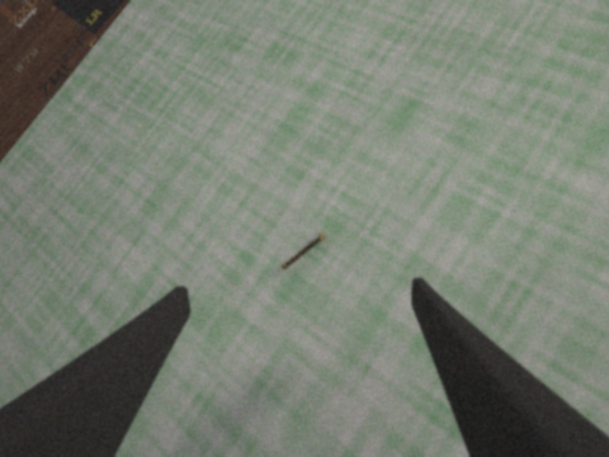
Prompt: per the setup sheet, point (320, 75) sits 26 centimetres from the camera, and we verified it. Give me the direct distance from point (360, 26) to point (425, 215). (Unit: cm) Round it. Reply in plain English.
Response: Measured in 3D, the distance from point (360, 26) to point (425, 215) is 14 centimetres.

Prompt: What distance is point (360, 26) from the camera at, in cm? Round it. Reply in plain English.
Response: Relative to the camera, point (360, 26) sits at a depth of 26 centimetres.

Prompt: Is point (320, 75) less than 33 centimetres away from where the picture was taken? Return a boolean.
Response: true

